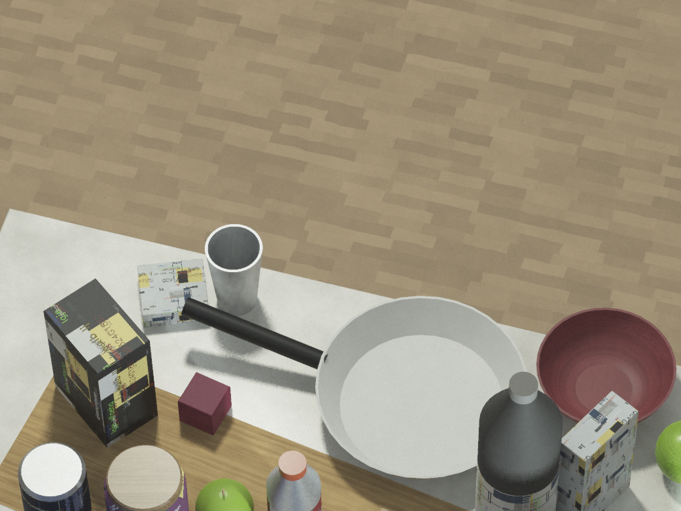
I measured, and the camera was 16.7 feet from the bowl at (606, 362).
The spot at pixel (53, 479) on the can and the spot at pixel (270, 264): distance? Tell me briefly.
5.9 feet
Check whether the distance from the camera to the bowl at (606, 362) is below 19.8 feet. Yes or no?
yes
